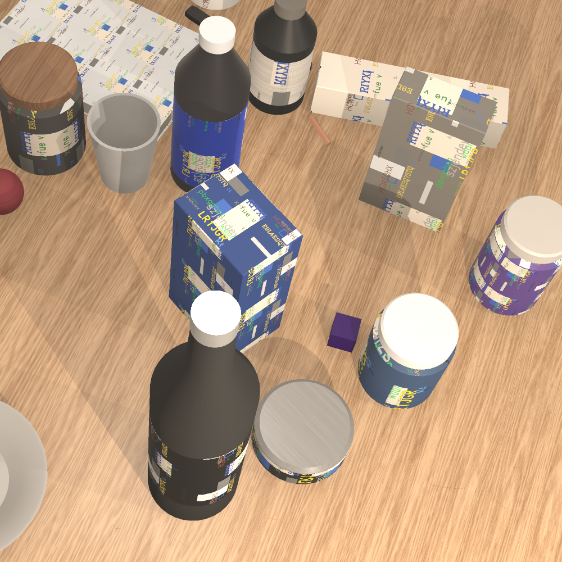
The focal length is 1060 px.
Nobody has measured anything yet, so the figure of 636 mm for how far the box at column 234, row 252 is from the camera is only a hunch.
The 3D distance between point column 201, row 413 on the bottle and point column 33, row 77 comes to 392 mm.
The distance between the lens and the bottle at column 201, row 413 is 700 mm.
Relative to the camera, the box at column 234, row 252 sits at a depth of 817 mm.
